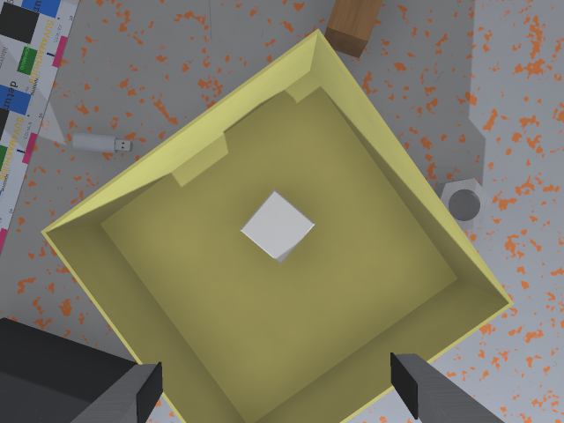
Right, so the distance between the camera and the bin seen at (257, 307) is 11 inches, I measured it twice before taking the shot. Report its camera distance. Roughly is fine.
The depth is 11 inches.
